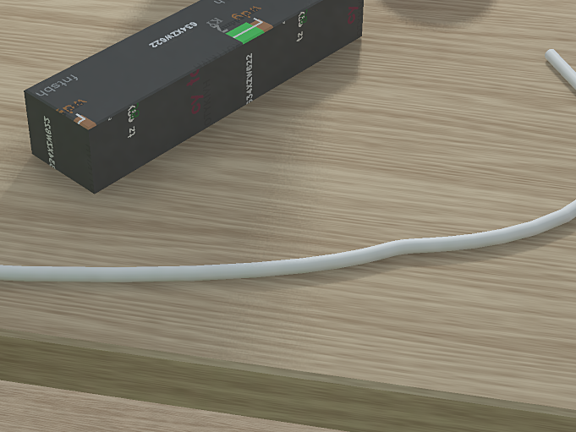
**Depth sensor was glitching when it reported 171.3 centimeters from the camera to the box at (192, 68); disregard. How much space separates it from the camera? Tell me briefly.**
The distance from the camera to the box at (192, 68) is 61.3 centimeters.

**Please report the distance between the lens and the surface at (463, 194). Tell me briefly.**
In camera coordinates, the surface at (463, 194) has a depth of 60.2 centimeters.

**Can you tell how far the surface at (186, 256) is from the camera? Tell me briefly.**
The camera sees the surface at (186, 256) at a depth of 56.8 centimeters.

